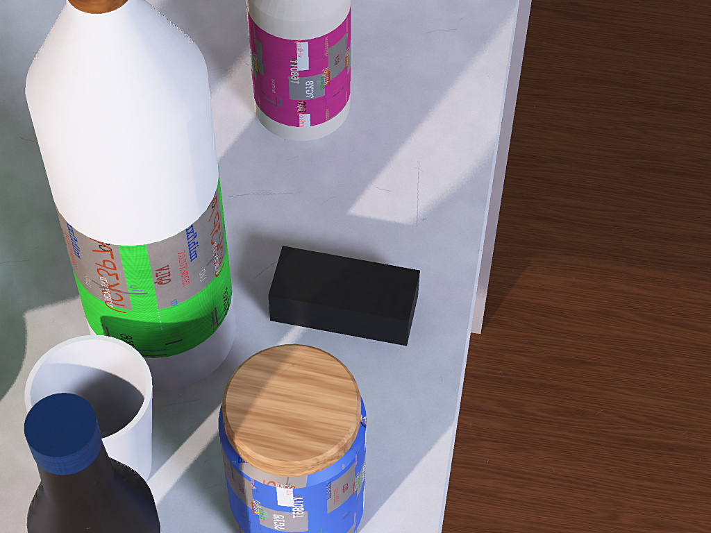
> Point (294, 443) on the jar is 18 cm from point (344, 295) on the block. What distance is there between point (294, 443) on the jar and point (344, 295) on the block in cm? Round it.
Using the given value, 18 cm.
